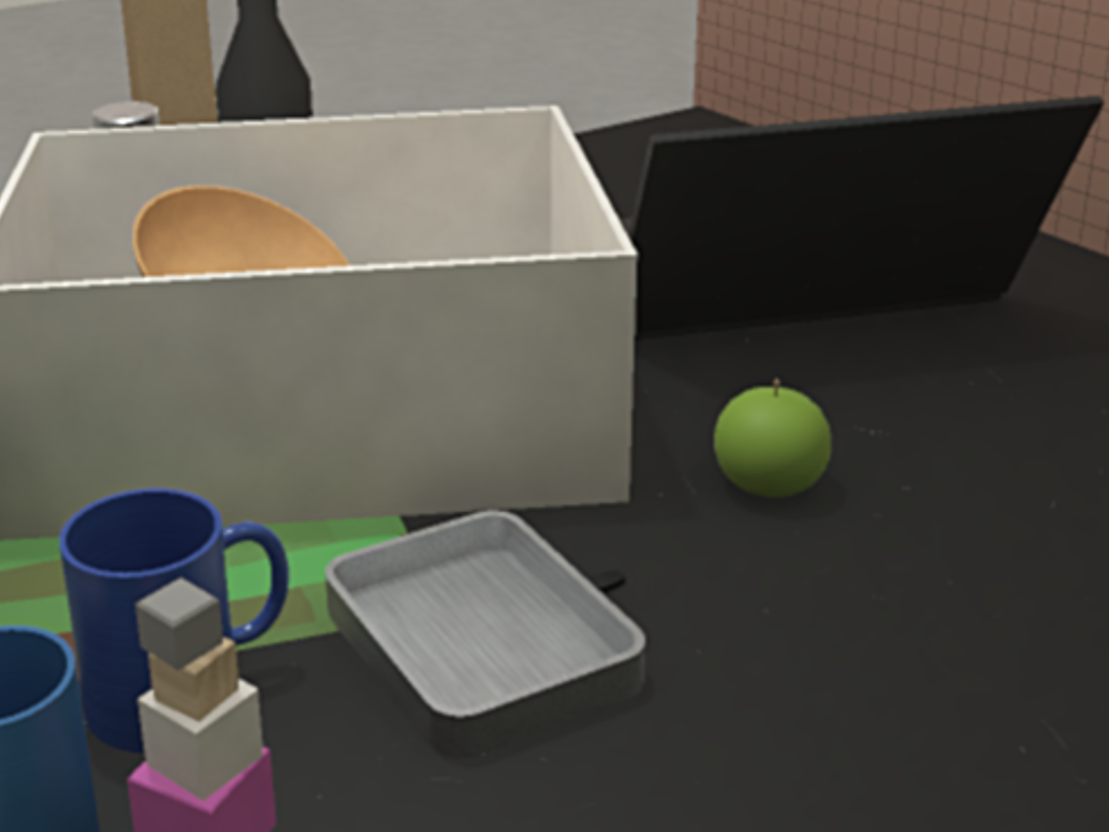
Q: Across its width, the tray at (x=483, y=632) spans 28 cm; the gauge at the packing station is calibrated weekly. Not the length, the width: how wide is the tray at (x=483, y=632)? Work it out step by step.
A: Physical size = 28.0 cm (as stated)
Answer: 28.0 cm
